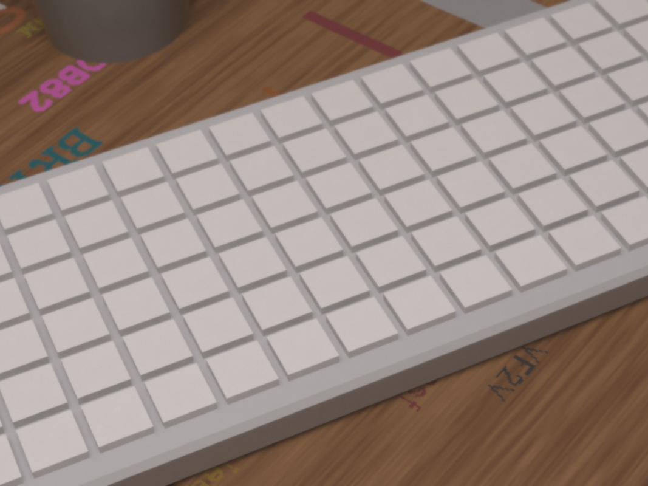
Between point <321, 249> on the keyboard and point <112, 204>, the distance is 71 mm.
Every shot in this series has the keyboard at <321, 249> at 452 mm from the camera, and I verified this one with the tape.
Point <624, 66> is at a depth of 511 mm.
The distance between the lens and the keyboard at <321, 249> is 452 mm.
